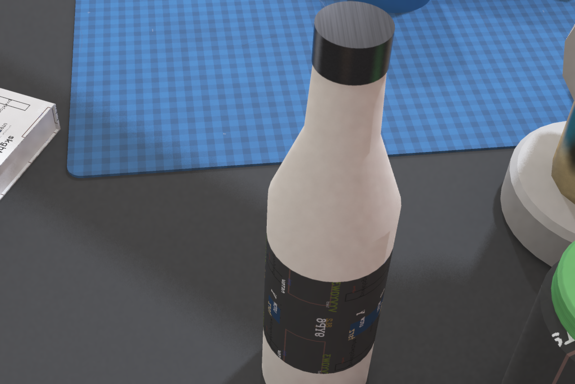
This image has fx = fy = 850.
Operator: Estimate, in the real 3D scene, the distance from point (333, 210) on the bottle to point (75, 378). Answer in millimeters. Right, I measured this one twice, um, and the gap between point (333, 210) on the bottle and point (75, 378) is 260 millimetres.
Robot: 260 millimetres
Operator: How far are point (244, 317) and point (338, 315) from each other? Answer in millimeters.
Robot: 151 millimetres
